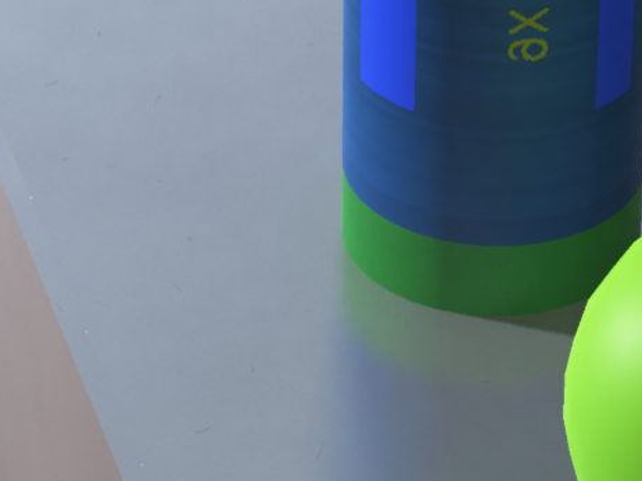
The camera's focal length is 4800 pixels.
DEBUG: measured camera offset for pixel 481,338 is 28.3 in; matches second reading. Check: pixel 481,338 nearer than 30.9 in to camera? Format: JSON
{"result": true}
